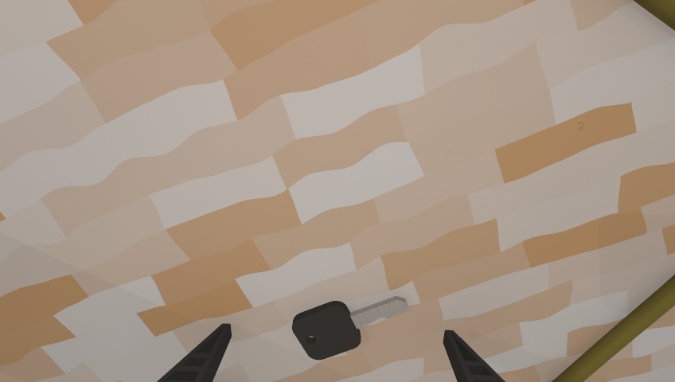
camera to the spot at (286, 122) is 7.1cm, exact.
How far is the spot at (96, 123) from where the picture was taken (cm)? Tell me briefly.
7cm.

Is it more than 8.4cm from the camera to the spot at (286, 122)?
no

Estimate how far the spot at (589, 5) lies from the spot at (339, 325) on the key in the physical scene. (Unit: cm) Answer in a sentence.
It comes to 9.8cm.

